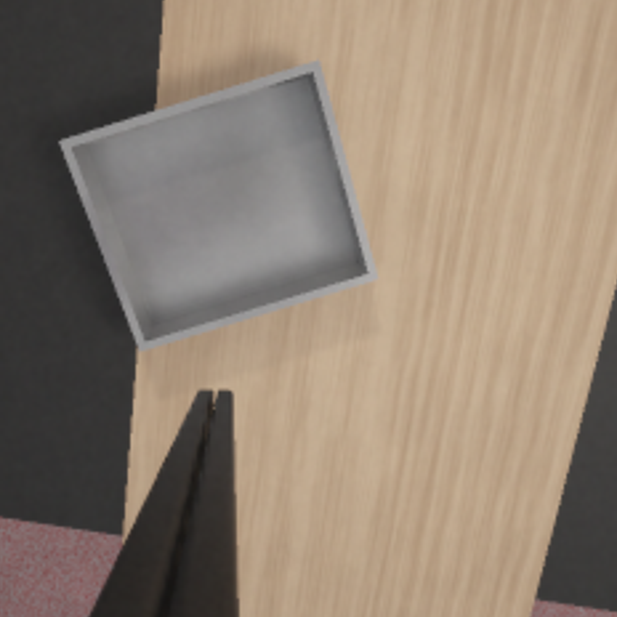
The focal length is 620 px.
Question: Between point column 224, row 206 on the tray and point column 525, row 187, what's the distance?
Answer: 18.5 centimeters.

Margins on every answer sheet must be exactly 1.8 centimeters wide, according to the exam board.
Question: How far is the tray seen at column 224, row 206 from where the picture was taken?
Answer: 36.8 centimeters.

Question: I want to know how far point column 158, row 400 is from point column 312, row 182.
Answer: 17.1 centimeters.

